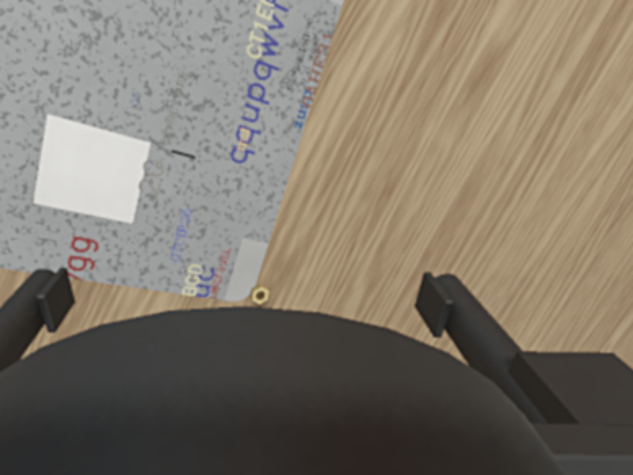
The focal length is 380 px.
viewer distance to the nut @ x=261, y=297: 23 cm
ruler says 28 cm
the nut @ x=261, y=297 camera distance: 28 cm
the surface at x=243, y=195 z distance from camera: 25 cm
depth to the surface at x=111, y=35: 19 cm
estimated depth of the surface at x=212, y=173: 24 cm
